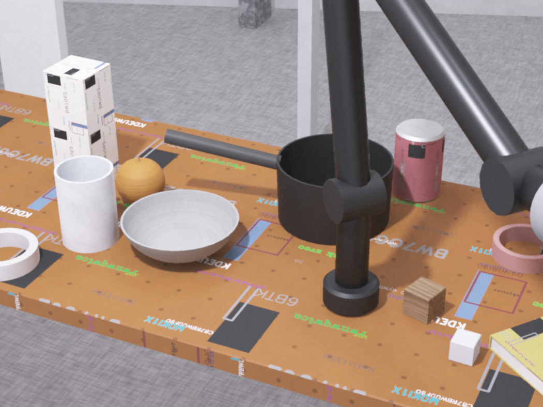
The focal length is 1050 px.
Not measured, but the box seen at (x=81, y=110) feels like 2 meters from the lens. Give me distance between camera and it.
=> ~1.56 meters
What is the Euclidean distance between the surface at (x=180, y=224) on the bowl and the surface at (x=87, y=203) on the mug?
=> ~0.15 meters
